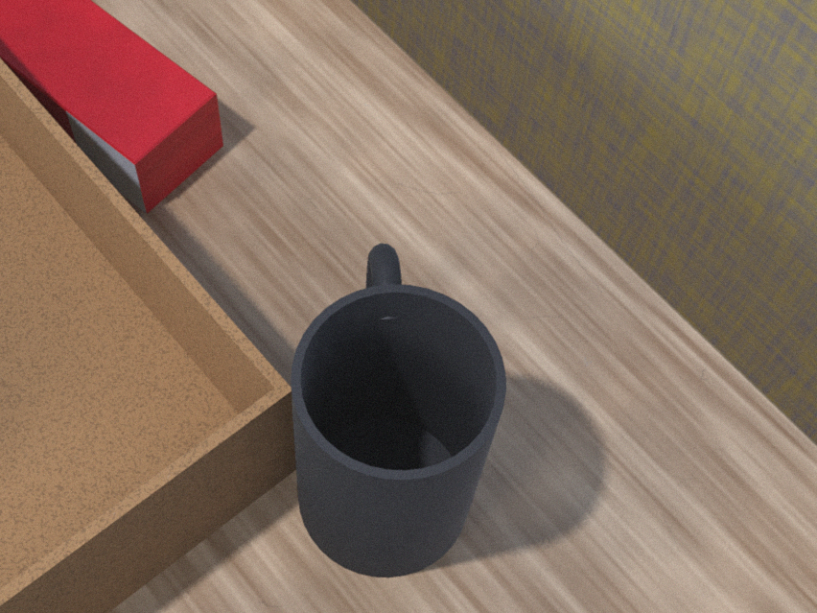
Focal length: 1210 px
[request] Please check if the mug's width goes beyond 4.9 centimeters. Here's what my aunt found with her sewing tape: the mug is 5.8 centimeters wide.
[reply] yes
